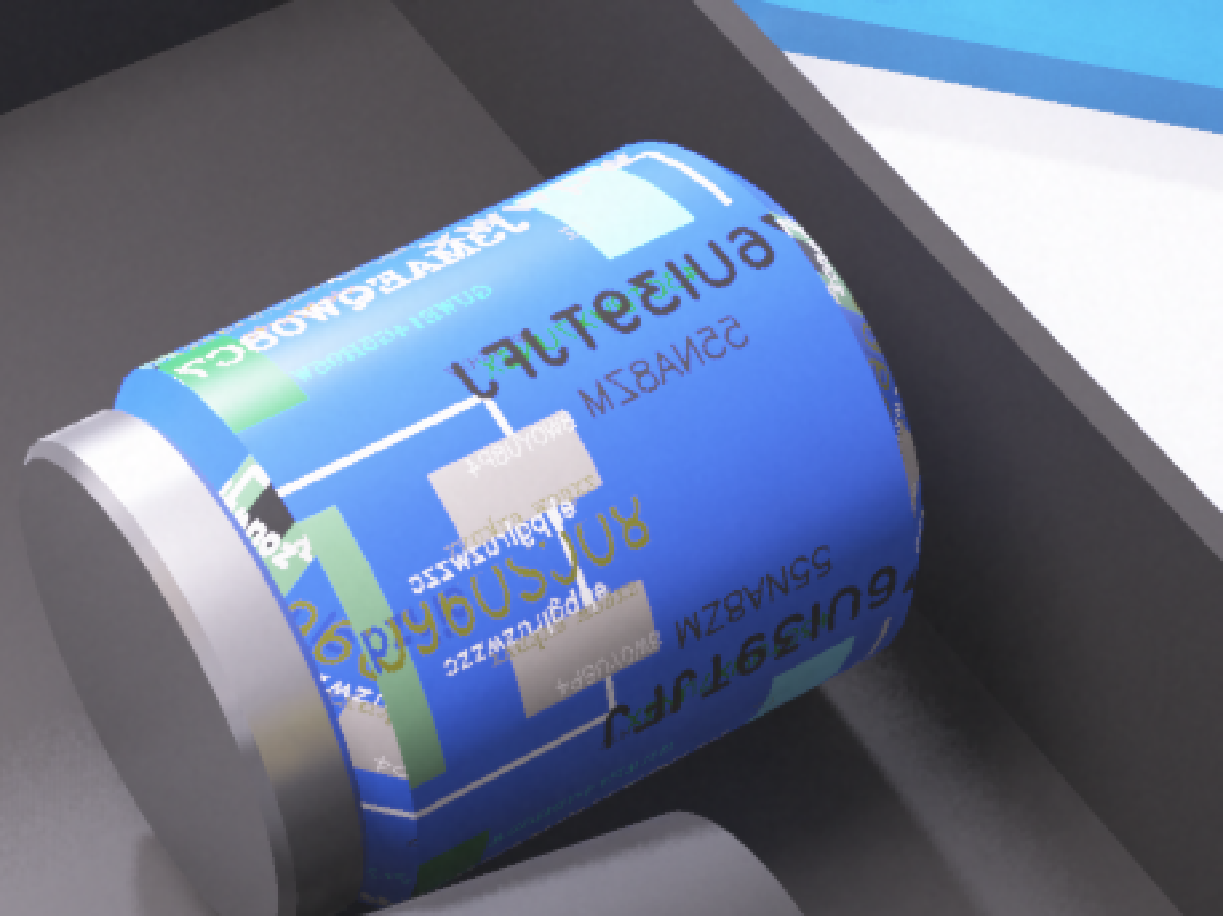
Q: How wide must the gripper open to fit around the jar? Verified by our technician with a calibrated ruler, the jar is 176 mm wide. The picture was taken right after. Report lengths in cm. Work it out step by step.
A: True size ≈ 17.6 cm, as given
Answer: 17.6 cm
